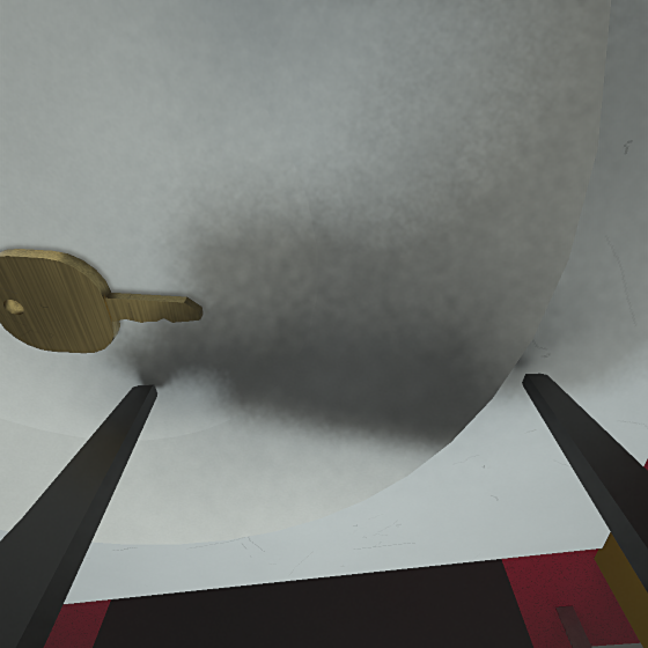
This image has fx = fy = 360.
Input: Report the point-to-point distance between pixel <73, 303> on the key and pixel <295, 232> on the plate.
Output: Approximately 5.1cm.
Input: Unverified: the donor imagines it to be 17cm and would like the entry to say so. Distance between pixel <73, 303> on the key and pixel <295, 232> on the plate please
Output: Approximately 5.1cm.
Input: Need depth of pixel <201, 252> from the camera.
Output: Approximately 7.4cm.
